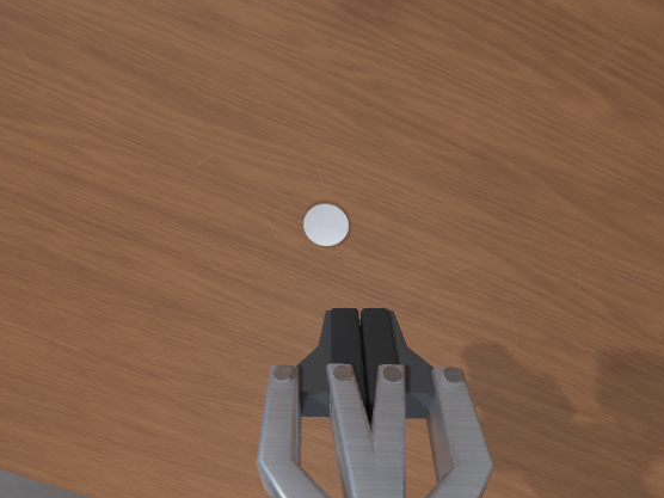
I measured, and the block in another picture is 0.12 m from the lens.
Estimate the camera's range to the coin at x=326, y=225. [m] 0.201 m.
